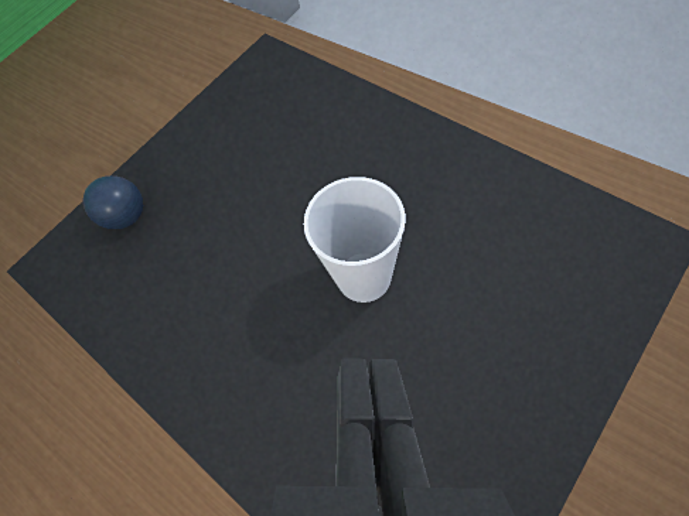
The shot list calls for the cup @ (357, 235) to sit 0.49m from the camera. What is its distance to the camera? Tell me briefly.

Approximately 0.398m.

